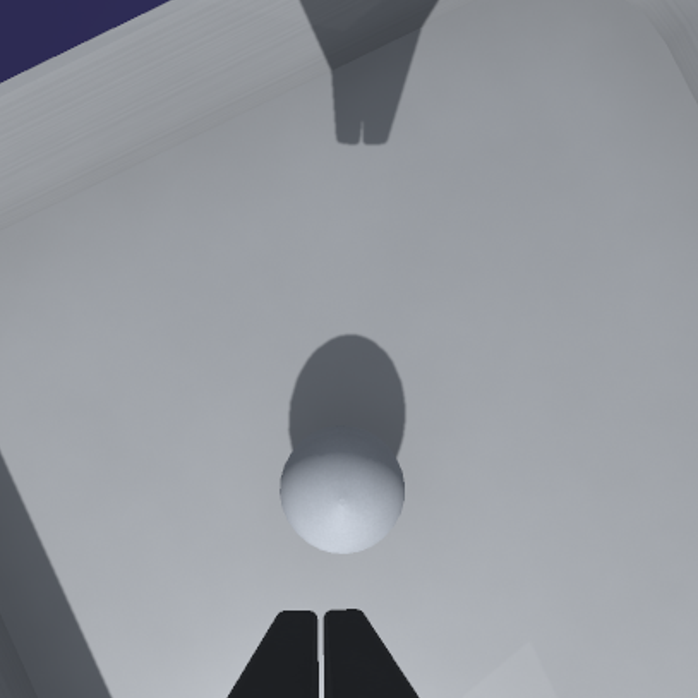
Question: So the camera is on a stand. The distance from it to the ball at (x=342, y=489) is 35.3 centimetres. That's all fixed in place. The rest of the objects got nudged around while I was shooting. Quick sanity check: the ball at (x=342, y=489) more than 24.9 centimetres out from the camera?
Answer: yes

